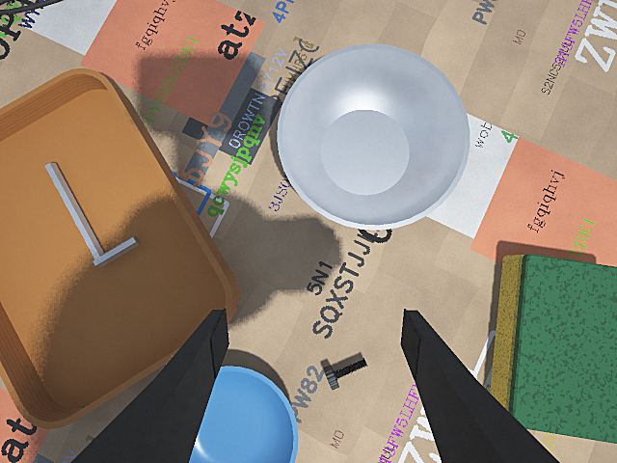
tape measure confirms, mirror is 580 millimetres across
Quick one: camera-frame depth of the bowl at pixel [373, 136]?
236 millimetres
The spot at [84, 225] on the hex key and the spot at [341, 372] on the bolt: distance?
197 millimetres
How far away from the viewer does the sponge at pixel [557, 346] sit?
197 millimetres
